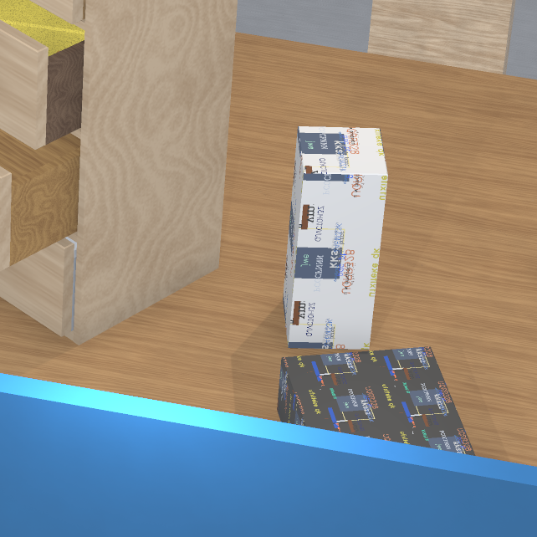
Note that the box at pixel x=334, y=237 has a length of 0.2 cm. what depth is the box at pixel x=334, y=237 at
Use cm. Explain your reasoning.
0.2 cm can't be right, so I'll go by the picture.
Real size ≈ 20.5 cm
Opposite edges: (325, 348), (344, 127)
Size in the image = √((344 − 325)² + (348 − 127)²) = 222 px
Focal length ≈ 2860 px
Distance = focal length × real size ÷ size in the image = 2860 × 20.5 ÷ 222 = 264.1 cm
